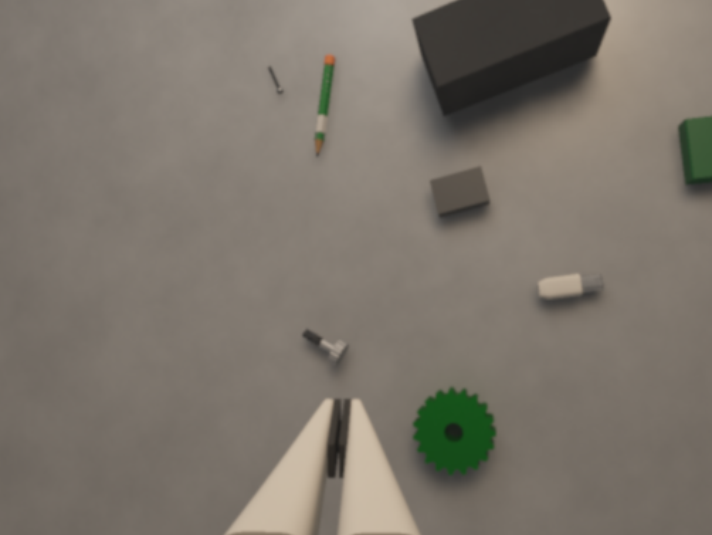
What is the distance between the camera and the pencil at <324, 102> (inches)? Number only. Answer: 18.1
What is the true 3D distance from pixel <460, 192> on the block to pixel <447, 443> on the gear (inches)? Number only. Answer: 7.2
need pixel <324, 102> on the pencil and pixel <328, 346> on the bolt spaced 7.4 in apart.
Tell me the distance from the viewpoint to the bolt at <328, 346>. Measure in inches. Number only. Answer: 17
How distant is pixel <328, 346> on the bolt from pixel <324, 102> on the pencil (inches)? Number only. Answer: 7.7
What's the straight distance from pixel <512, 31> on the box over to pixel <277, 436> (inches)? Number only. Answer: 13.6
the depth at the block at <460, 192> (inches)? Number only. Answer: 16.5
